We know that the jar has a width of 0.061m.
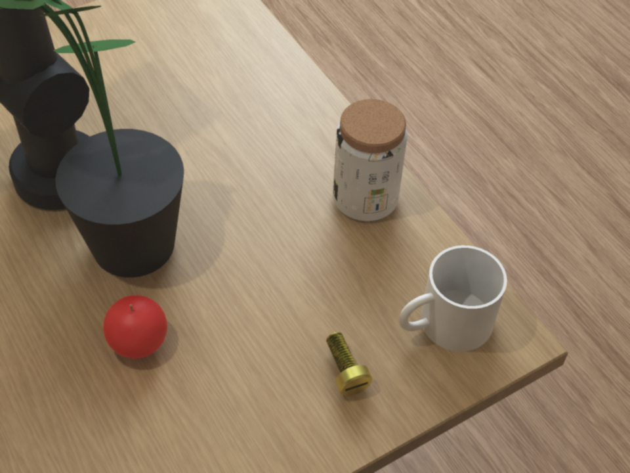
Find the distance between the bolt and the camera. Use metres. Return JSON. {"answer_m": 0.807}
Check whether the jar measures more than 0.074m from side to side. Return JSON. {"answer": false}
